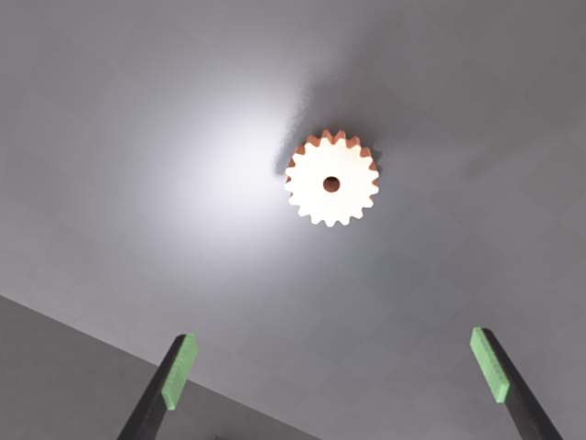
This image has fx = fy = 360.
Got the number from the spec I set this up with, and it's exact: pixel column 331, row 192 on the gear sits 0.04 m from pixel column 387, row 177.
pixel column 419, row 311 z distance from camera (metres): 0.26
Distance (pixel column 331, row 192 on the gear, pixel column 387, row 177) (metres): 0.04
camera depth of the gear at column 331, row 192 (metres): 0.21
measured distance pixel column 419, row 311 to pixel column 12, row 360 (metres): 2.35
